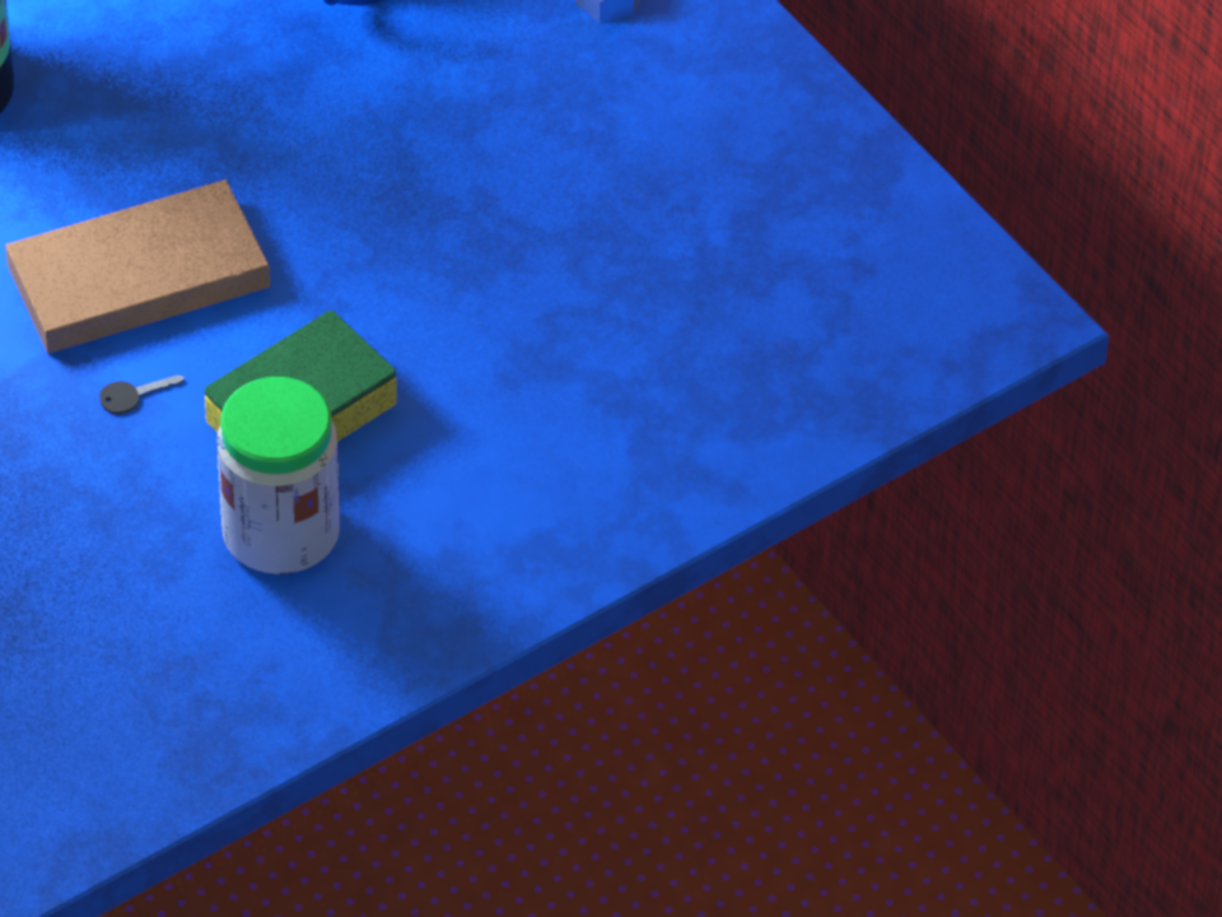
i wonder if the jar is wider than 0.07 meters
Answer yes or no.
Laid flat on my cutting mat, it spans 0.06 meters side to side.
no
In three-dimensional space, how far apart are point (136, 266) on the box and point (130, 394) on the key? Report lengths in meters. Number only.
0.08
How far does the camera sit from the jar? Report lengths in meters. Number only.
2.83
